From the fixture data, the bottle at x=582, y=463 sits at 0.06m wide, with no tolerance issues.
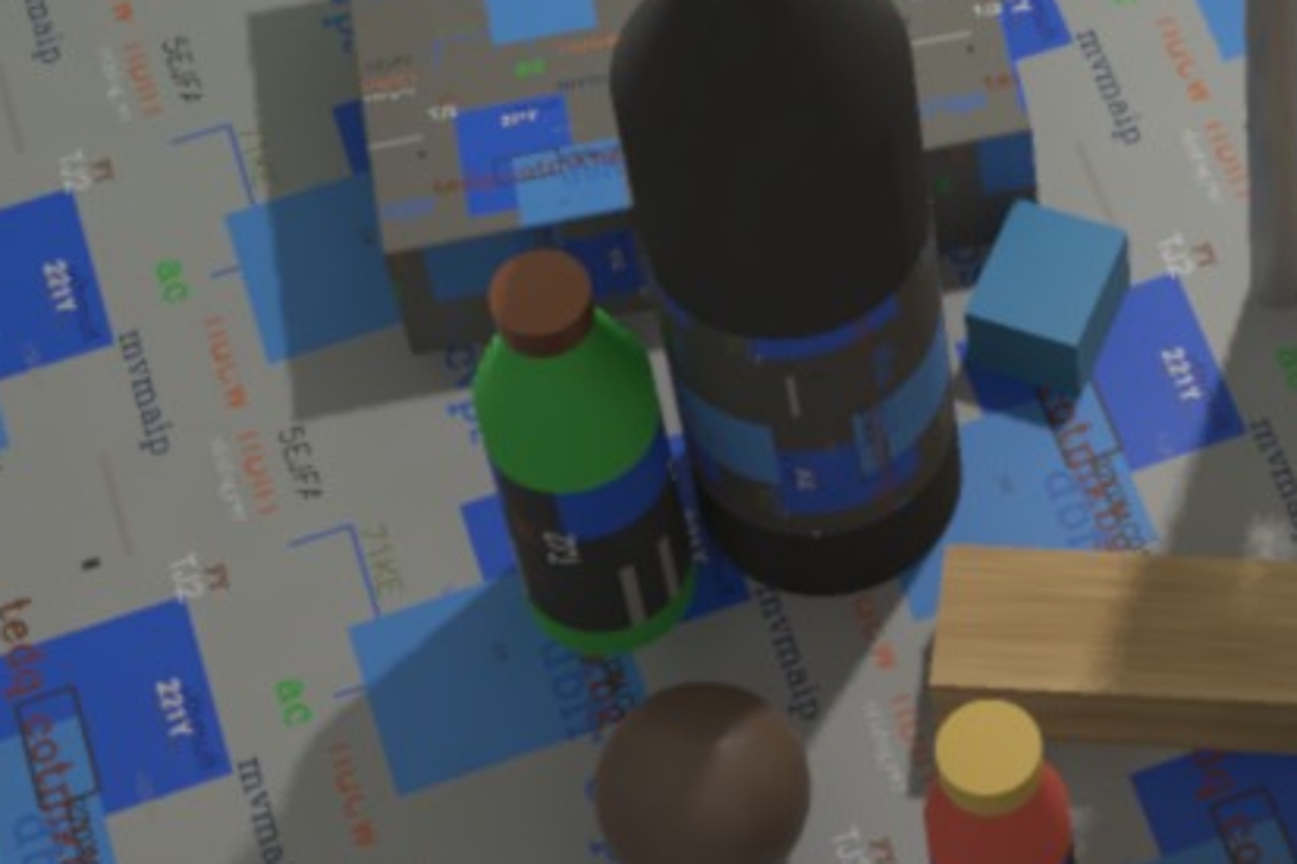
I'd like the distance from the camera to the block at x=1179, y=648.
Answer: 1.64m
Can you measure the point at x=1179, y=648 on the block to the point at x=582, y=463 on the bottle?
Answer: 0.22m
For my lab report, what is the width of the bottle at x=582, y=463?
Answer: 0.06m
